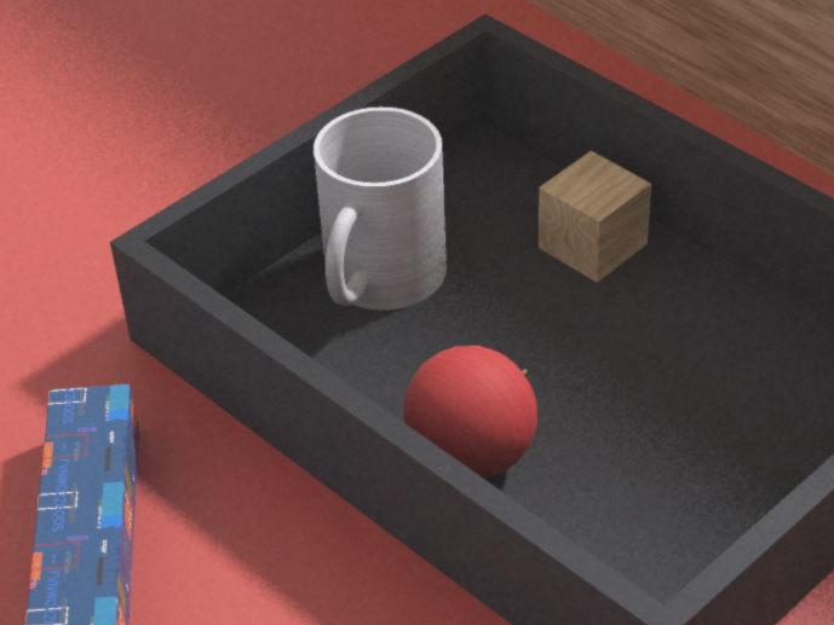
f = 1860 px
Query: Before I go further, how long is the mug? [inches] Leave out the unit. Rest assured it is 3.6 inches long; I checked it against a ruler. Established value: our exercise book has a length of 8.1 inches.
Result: 3.6
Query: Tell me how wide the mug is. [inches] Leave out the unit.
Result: 2.2
